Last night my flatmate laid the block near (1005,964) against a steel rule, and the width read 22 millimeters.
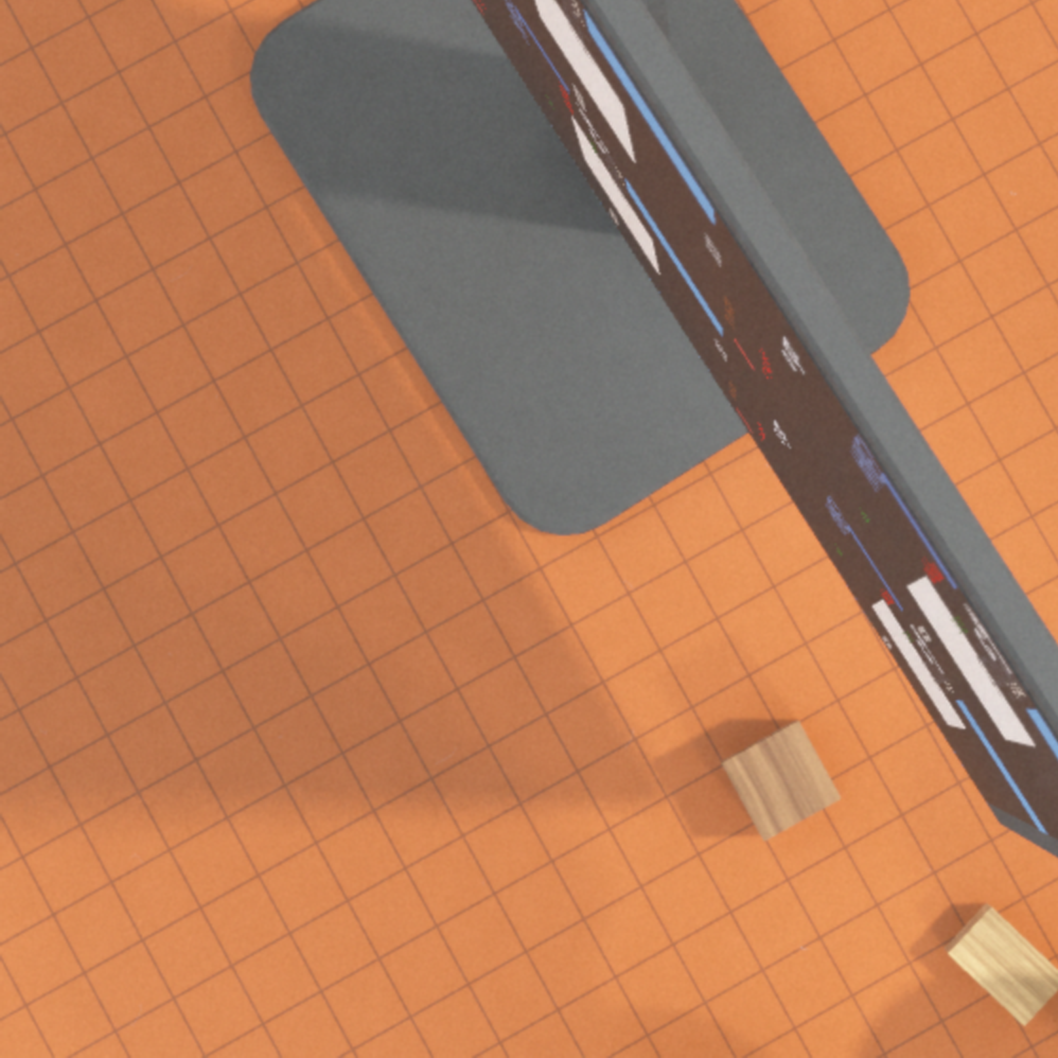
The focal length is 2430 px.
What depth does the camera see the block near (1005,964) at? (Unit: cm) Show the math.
True size = 2.2 cm (as stated)
Edges: (983, 987), (1026, 942)
Size in pixels = sqrt((1026 - 983)^2 + (987 - 942)^2) = 62 px
Distance from the camera = focal length * true size / size in pixels = 2430 * 2.2 / 62 = 86.2 cm
